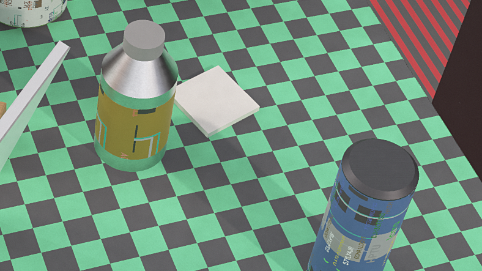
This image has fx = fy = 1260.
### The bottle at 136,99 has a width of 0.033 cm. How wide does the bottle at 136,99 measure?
0.033 cm can't be right. It looks like about 5.7 cm.

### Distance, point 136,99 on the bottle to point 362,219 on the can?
19.1 cm.

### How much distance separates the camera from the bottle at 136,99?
92.5 cm.

